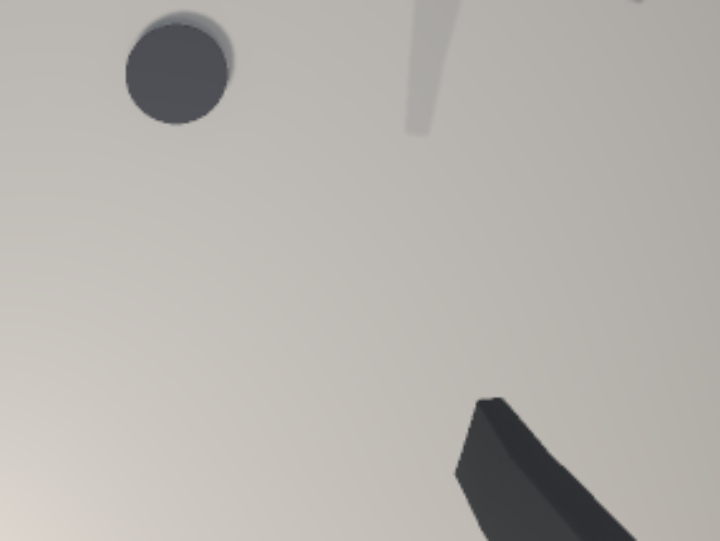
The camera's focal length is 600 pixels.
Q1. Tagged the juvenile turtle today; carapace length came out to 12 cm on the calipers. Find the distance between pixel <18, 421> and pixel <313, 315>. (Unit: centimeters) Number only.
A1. 10

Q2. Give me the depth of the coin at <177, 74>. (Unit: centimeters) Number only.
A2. 13

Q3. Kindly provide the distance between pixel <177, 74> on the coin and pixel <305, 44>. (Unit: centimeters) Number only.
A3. 3

